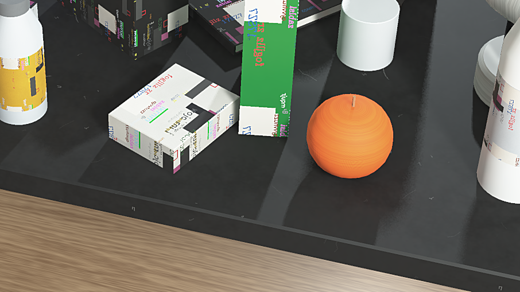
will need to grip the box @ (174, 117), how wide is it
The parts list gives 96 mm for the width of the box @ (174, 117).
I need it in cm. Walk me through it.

True size = 9.6 cm (from the question)
There's nothing to calculate: the width is 9.6 cm.
